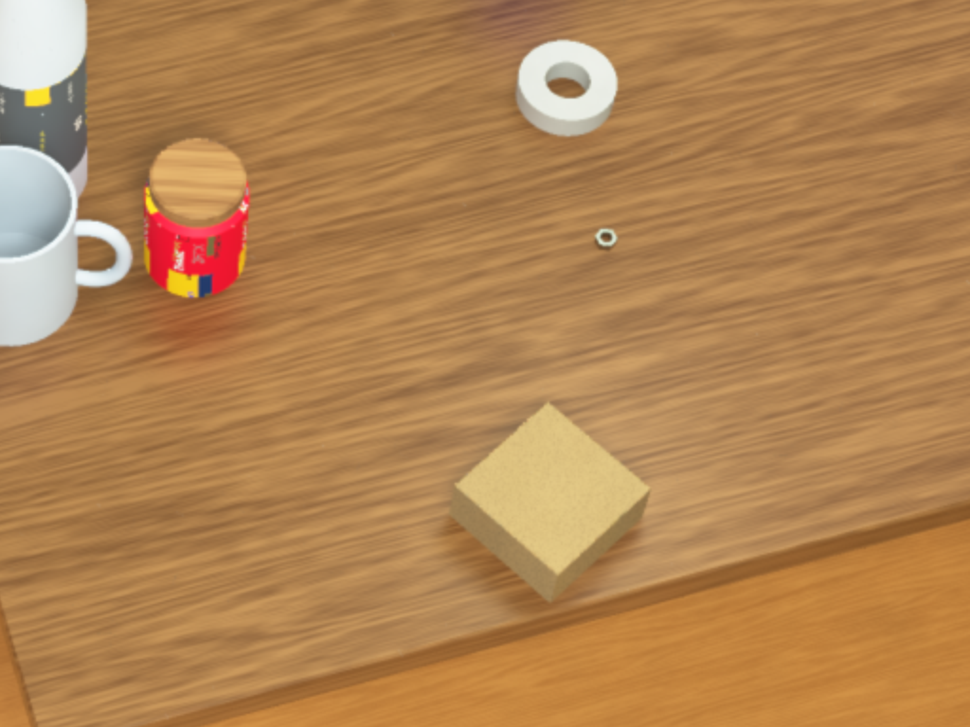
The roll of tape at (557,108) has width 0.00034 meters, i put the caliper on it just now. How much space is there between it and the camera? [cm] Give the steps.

0.00034 meters can't be right, so I'll go by the picture.
Actual size ≈ 6.7 cm
Edge pixels: (517, 77), (612, 98)
Apparent size = sqrt((612 - 517)^2 + (98 - 77)^2) = 97 px
Focal length ≈ 3020 px
Depth = focal length * actual size / apparent size = 3020 * 6.7 / 97 = 208.6 cm
